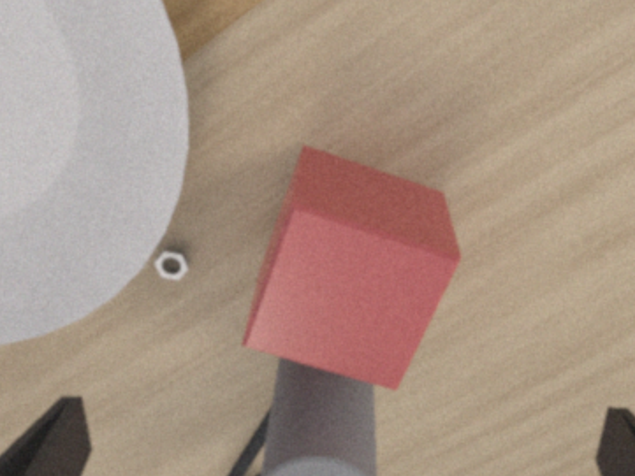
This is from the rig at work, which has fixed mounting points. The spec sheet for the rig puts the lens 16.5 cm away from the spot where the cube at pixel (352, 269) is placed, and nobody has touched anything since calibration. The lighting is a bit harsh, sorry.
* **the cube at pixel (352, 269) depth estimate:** 16.5 cm
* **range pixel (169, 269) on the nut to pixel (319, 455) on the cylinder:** 7.3 cm
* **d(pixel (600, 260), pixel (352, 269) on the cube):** 8.3 cm
